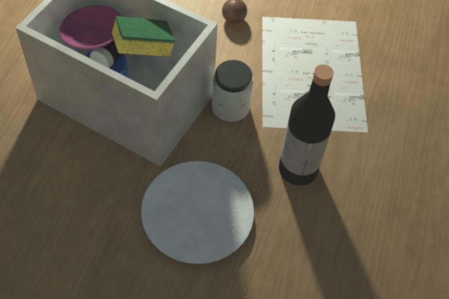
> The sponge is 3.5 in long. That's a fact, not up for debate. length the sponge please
Based on your figure, 3.5 in.
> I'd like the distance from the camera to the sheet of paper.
45.8 in from the camera.
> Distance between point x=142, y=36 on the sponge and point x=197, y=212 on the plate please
10.5 in
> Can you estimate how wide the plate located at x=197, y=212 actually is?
6.4 in
